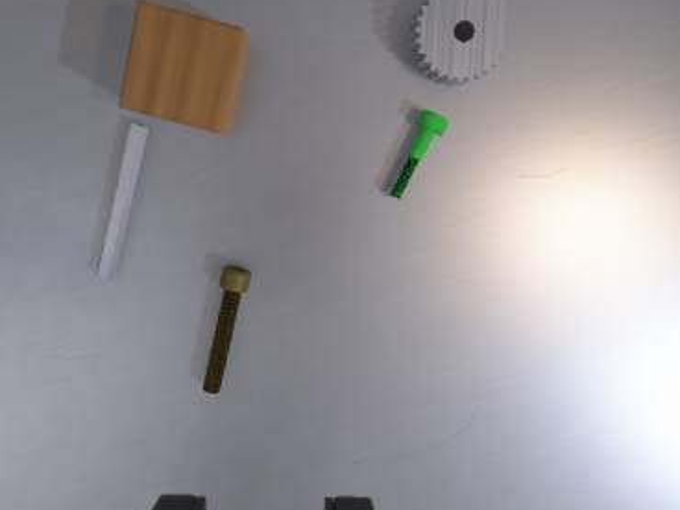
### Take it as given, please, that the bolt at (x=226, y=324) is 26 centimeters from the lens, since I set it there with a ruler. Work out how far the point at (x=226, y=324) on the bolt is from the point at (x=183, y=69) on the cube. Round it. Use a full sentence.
Measured point to point, the point at (x=226, y=324) on the bolt and the point at (x=183, y=69) on the cube are 10 centimeters apart.

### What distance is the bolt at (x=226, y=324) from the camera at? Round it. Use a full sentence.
The depth at the bolt at (x=226, y=324) is 26 centimeters.

